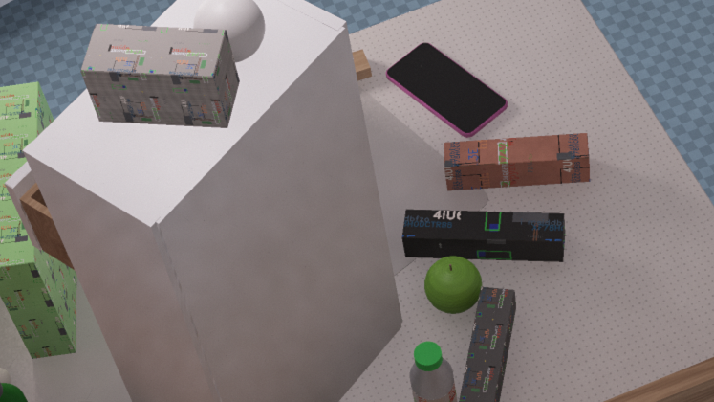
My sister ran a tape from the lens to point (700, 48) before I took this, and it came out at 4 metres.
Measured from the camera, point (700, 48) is 4 metres away.
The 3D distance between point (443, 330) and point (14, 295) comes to 0.6 metres.
